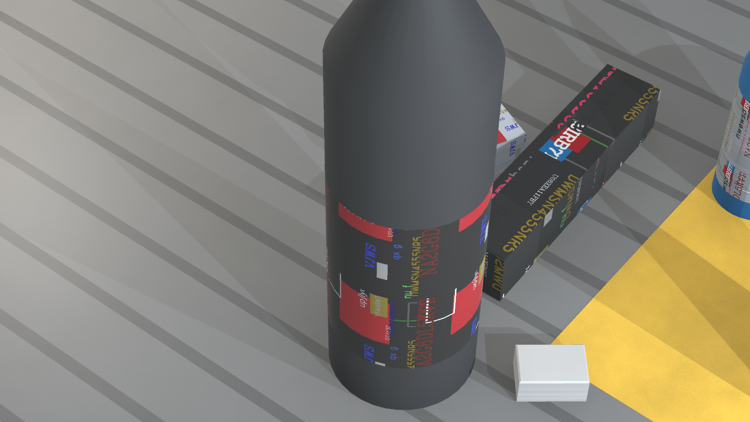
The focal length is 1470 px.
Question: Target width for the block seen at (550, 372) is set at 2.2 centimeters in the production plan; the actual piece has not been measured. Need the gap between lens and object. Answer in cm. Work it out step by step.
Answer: Actual size ≈ 4.2 cm
Edges: (514, 372), (587, 372)
Size in pixels = 587 - 514 = 73 px
Distance from the camera = focal length · actual size / size in pixels = 1470 · 4.2 / 73 = 84.6 cm
